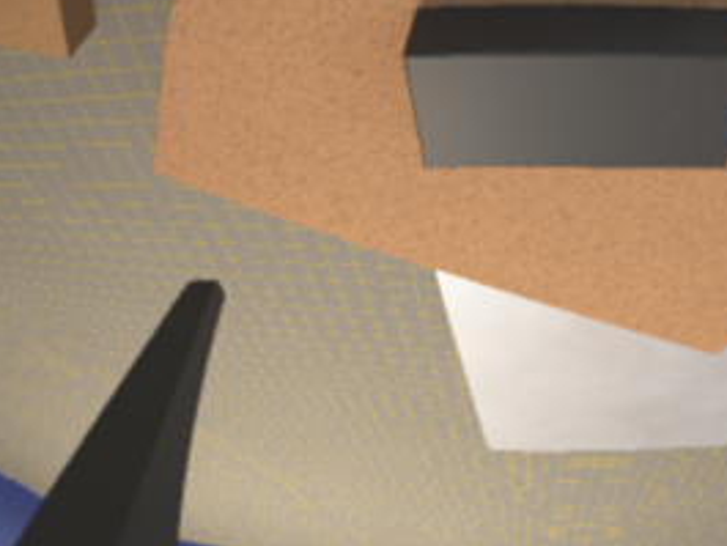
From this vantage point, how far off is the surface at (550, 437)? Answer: 438 mm
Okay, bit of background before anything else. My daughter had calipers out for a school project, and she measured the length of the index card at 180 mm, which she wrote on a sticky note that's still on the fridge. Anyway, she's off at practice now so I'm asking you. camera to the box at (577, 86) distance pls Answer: 146 mm
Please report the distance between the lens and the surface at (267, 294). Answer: 348 mm
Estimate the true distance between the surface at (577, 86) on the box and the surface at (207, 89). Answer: 114 mm
